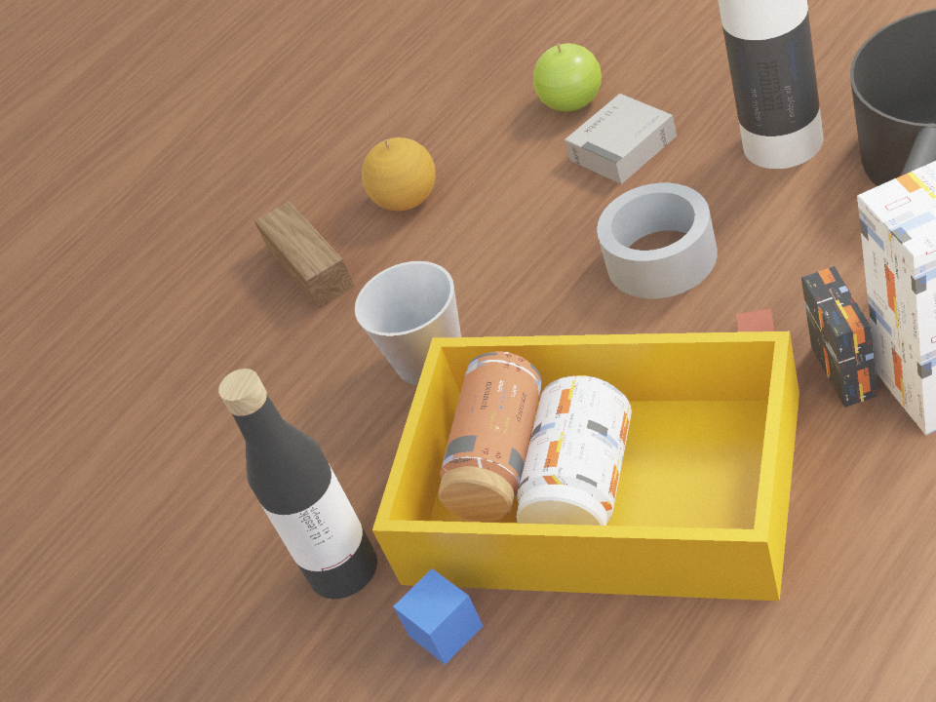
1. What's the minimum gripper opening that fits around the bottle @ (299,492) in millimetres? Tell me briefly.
The bottle @ (299,492) measures 58mm across.
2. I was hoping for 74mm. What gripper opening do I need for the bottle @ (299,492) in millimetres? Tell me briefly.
The physical width of the bottle @ (299,492) comes out to 58mm.
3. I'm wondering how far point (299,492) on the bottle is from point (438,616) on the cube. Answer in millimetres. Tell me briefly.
Straight-line distance, point (438,616) on the cube to point (299,492) on the bottle: 139mm.
